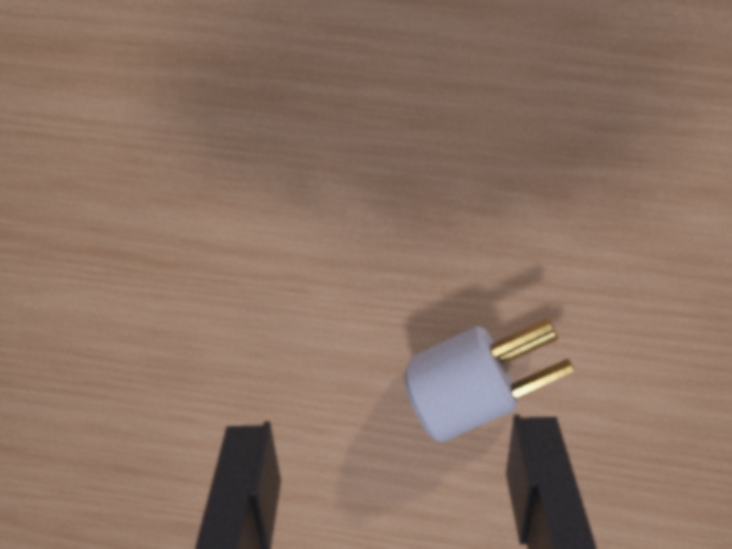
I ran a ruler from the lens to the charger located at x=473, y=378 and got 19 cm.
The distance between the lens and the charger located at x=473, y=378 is 19 cm.
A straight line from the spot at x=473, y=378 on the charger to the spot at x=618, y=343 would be 6 cm long.
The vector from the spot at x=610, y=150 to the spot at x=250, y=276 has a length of 13.1 cm.
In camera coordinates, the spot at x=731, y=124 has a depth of 19.4 cm.
